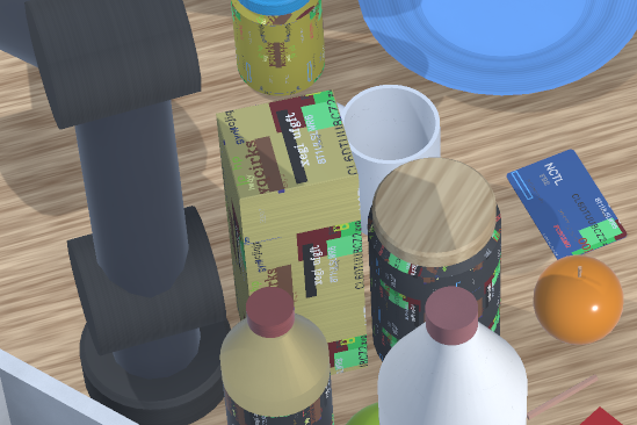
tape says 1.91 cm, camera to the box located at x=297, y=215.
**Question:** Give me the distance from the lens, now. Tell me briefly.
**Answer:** Roughly 1.91 metres. The 1.91 cm figure must have the wrong number or unit.

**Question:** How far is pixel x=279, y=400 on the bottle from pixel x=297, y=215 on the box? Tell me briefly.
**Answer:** approx 0.12 metres

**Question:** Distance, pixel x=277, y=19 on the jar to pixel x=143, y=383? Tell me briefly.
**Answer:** roughly 0.29 metres

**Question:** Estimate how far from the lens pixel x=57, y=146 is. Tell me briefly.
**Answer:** Estimated at 2.19 metres.

